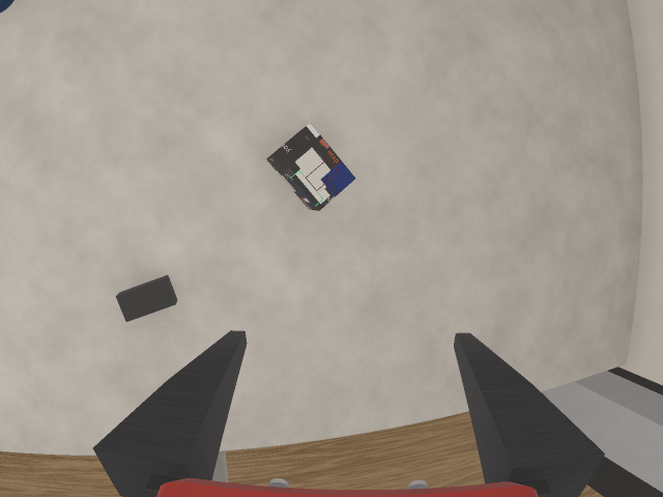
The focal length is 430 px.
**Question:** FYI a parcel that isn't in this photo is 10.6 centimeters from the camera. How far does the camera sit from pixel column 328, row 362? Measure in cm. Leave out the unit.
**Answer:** 47.4

